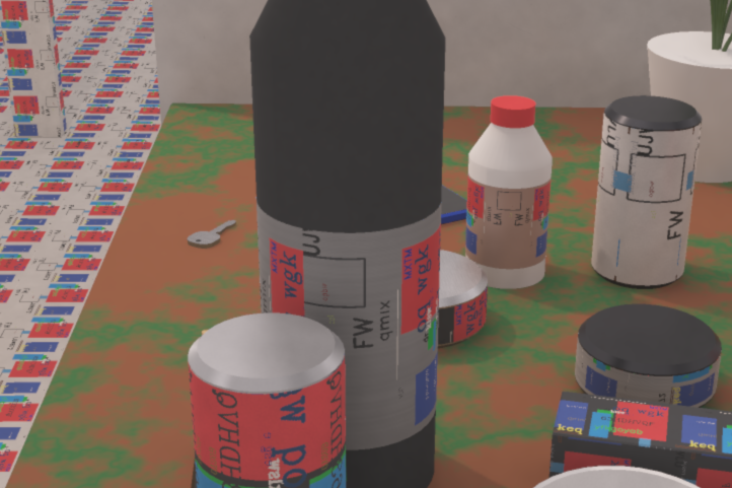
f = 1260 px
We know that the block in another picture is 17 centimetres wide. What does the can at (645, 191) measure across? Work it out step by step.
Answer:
Depth ≈ 86.0 cm
Opposite edges: (598, 188), (691, 196)
Span in the image = √((691 - 598)² + (196 - 188)²) = 93 px
True span = depth × span in the image / focal length = 86.0 × 93 / 1260 = 6.3 cm
